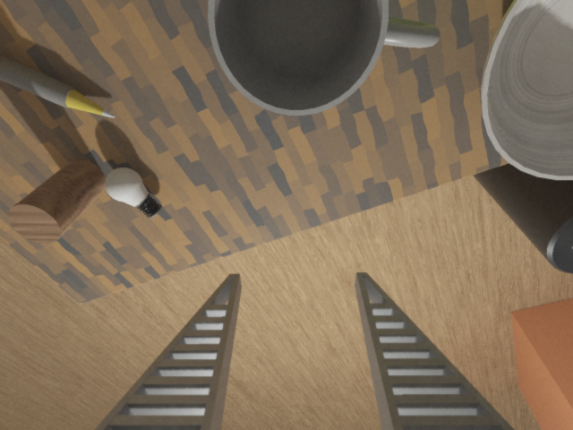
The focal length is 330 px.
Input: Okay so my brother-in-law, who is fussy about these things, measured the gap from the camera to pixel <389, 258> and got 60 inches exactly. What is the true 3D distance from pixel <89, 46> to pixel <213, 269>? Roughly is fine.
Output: approximately 54 inches
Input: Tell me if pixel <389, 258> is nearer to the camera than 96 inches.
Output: yes
